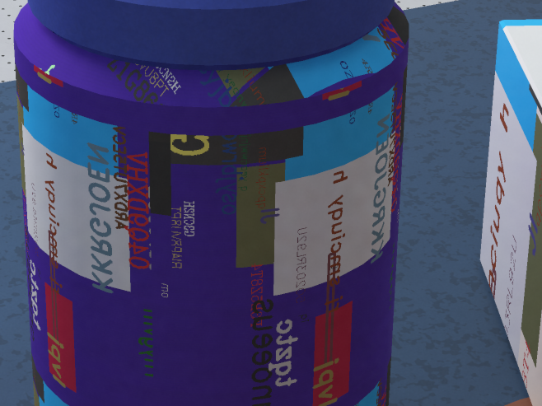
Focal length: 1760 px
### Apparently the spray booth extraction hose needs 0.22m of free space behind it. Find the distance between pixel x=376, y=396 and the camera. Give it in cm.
38 cm

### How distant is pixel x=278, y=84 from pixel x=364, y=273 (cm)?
5.1 cm

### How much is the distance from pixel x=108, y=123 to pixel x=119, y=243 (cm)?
2.5 cm

